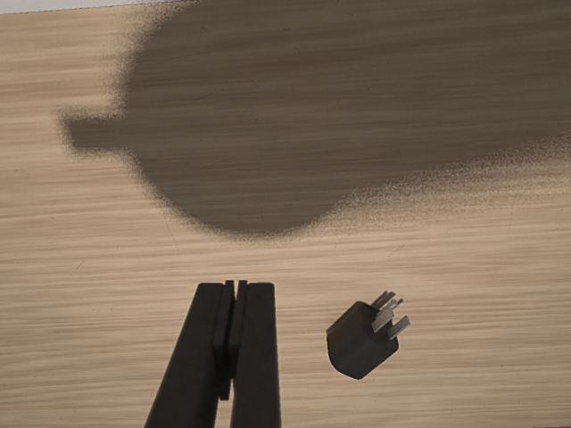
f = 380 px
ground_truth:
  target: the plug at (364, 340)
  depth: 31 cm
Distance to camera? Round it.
31 cm.
